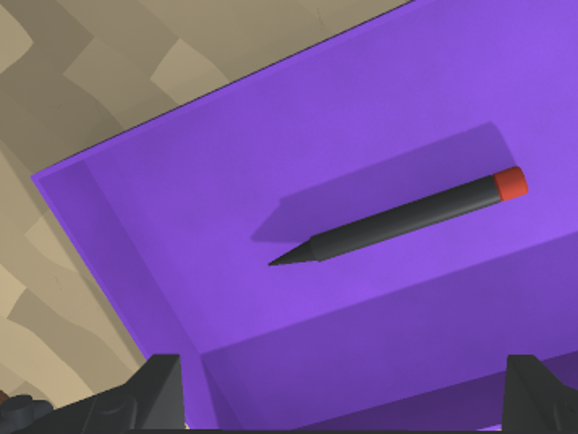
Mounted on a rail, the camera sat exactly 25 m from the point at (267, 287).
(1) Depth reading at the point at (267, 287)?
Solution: That 25 m doesn't fit this picture. I'd estimate 25 cm.
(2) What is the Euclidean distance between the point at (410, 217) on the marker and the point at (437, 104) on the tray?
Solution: Roughly 5 cm in a straight line.
